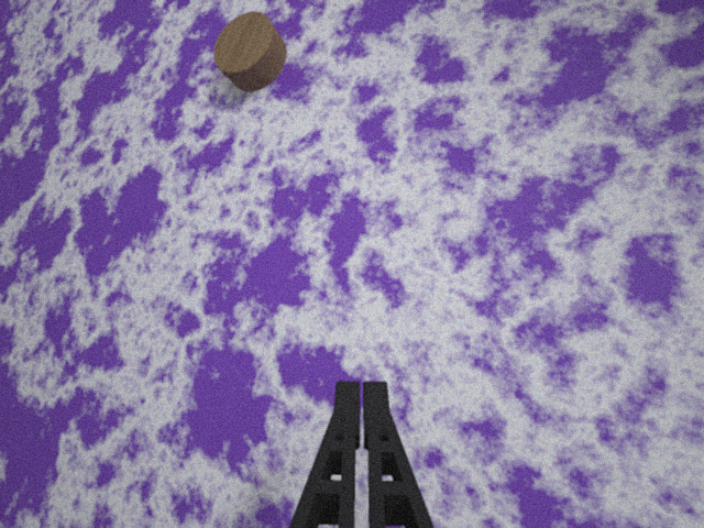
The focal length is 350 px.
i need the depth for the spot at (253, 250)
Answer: roughly 23.3 cm
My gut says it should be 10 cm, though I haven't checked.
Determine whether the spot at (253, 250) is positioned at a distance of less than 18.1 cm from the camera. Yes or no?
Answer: no
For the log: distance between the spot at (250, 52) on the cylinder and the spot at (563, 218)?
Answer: roughly 22.8 cm
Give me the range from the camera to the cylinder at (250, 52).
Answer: roughly 24.2 cm
